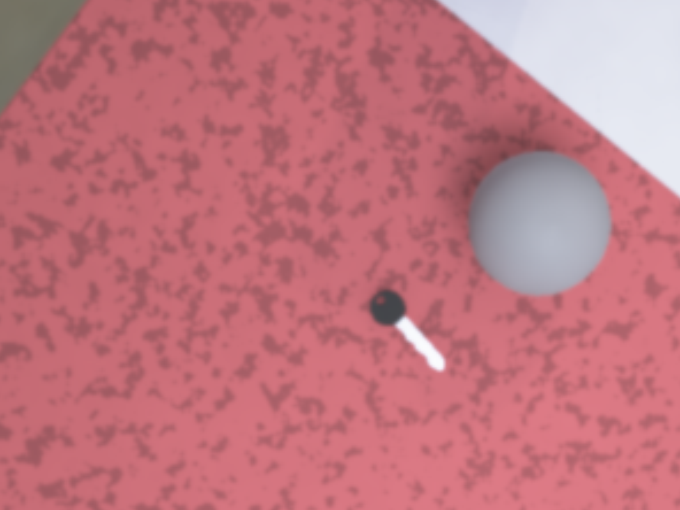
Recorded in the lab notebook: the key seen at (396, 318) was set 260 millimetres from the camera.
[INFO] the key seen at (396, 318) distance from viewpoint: 260 millimetres
